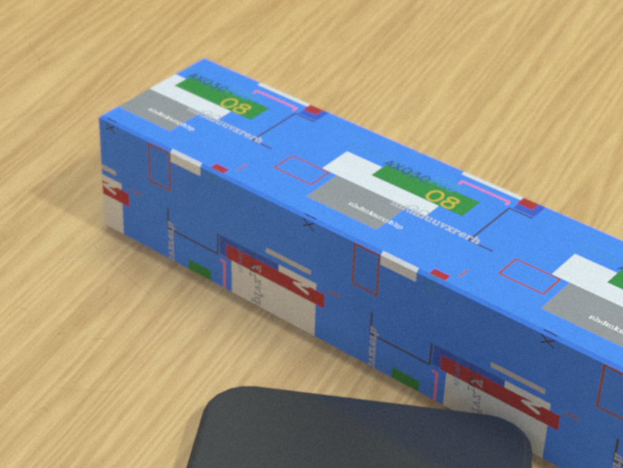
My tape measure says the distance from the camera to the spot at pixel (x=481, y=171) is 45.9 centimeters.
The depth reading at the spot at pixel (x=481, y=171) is 45.9 centimeters.
